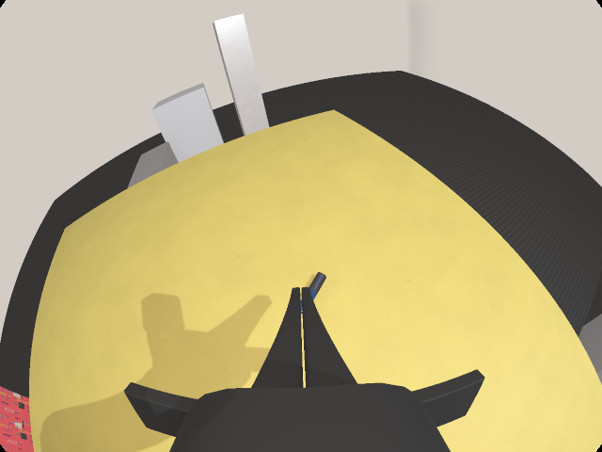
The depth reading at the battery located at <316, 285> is 216 mm.
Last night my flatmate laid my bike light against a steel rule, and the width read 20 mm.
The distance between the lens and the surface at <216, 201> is 343 mm.
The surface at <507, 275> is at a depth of 188 mm.
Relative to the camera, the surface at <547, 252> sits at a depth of 1000 mm.
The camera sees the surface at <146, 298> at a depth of 239 mm.
